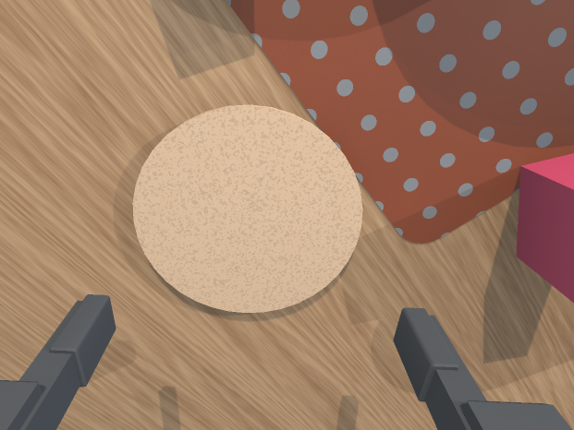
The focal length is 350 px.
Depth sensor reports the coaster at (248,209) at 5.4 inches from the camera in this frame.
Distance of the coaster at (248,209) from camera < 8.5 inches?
yes

